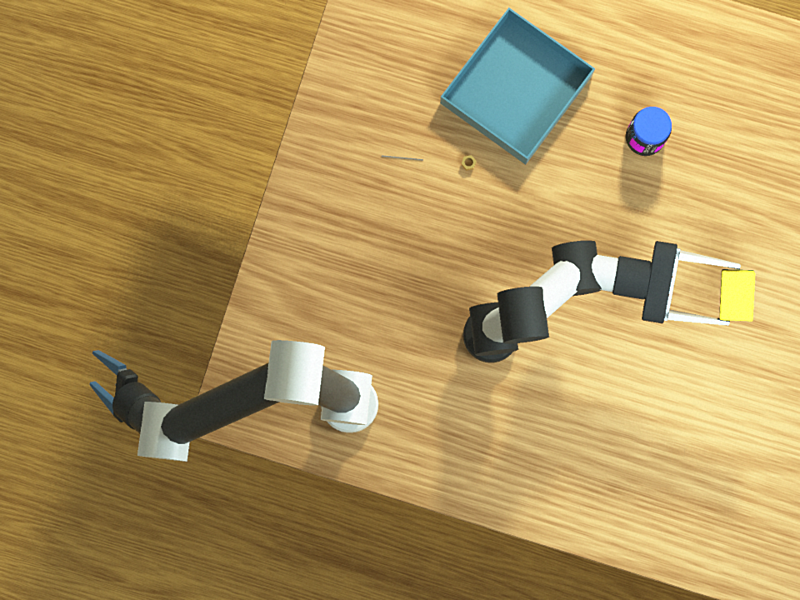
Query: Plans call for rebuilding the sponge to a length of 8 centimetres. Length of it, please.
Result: 9 centimetres
